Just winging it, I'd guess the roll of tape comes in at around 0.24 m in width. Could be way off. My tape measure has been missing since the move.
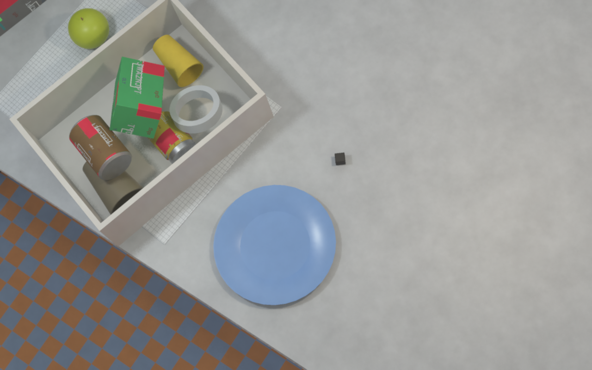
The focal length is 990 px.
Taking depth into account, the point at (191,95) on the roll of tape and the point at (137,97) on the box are 0.13 m apart.
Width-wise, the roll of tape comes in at 0.1 m.
